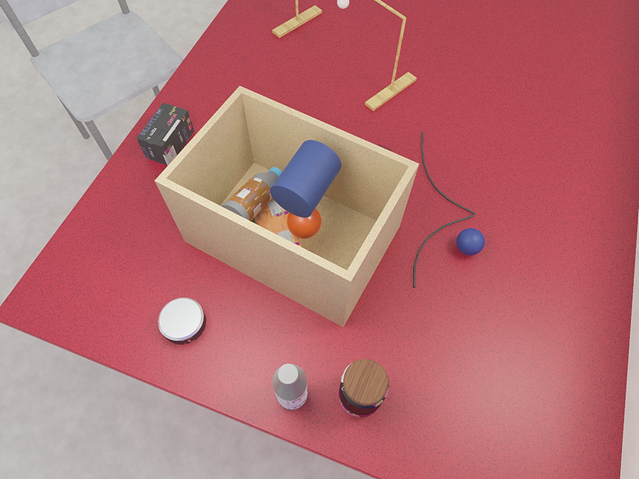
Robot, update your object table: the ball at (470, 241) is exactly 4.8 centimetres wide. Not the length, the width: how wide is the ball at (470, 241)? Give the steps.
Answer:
True size ≈ 4.8 cm (from the question)
No estimate is needed, so the answer is 4.8 cm.
